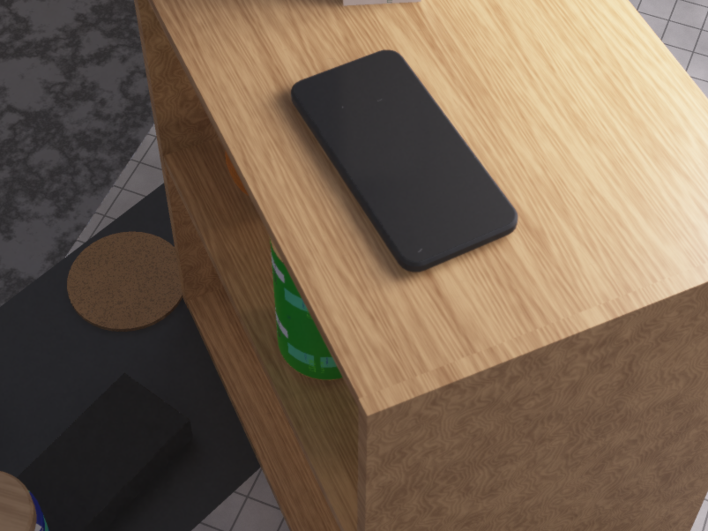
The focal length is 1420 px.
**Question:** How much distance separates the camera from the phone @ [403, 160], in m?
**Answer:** 0.771

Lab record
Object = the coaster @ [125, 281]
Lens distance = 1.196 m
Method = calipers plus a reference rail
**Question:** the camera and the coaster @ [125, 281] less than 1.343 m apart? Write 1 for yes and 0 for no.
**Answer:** 1

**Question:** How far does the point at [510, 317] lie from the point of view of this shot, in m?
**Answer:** 0.722

